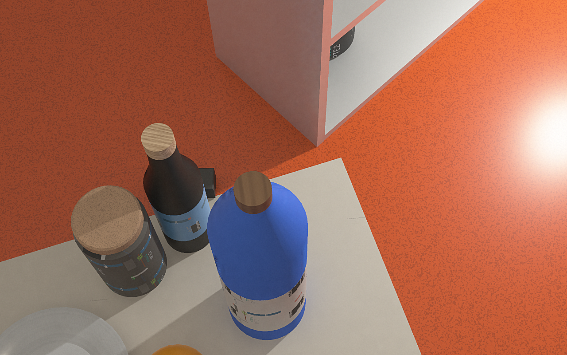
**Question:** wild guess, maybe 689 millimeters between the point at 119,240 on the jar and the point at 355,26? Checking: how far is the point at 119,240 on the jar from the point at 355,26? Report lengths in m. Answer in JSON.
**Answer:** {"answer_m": 0.457}

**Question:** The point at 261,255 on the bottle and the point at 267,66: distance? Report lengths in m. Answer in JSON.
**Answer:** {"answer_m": 0.336}

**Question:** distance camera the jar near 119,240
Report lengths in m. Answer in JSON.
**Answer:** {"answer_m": 0.755}

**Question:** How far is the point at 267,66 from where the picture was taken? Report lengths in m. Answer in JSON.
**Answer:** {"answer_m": 0.914}

